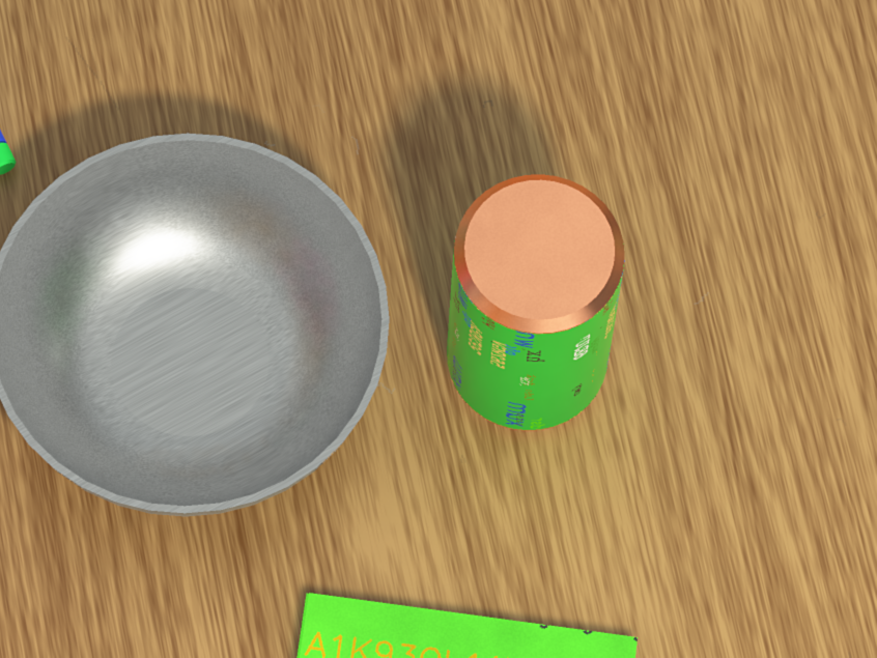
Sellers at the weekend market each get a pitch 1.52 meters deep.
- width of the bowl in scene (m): 0.16
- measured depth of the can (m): 1.71
